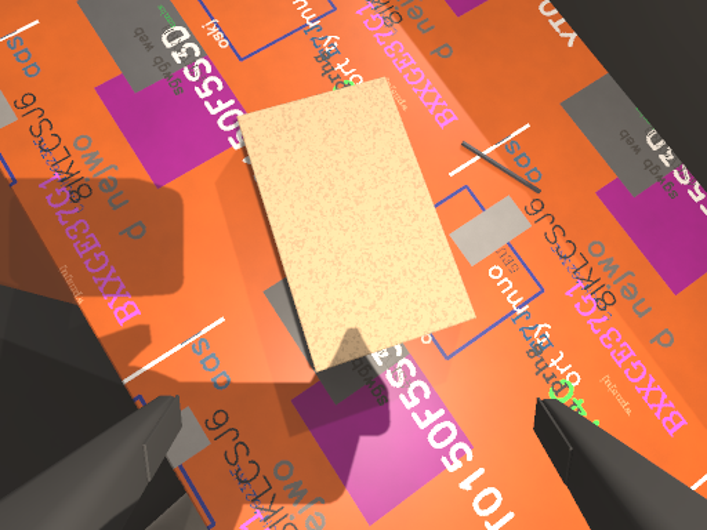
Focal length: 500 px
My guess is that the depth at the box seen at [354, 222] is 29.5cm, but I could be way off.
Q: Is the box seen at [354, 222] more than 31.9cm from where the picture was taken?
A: yes
